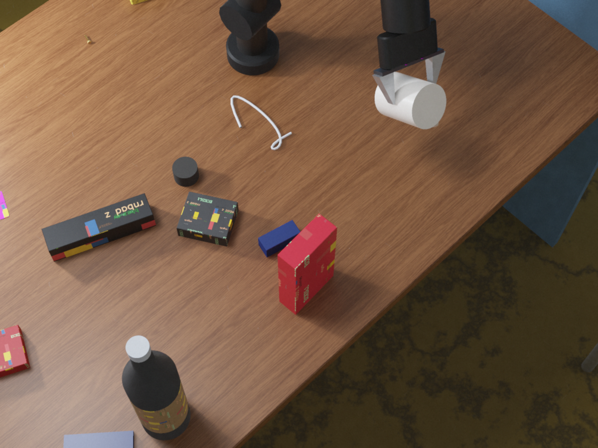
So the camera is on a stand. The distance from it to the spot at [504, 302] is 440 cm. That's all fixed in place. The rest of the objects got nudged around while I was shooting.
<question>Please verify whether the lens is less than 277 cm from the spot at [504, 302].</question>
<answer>no</answer>
